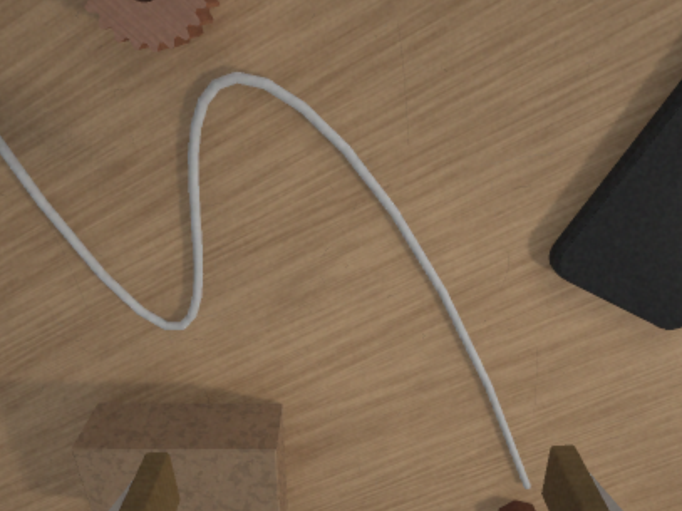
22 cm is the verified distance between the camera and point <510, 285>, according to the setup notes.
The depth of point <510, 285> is 22 cm.
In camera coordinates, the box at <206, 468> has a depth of 23 cm.
